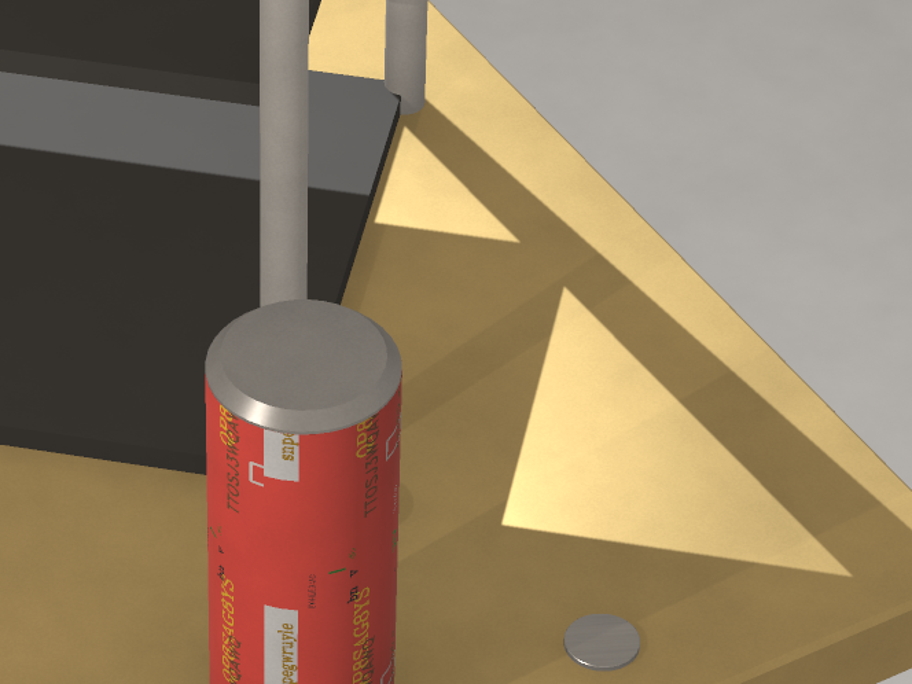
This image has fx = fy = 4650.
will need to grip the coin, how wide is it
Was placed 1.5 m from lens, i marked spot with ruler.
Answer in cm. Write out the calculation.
Depth = 150.0 cm, as given
Opposite edges: (565, 642), (639, 642)
Span in the image = 639 - 565 = 74 px
True span = depth * span in the image / focal length = 150.0 * 74 / 4650 = 2.4 cm
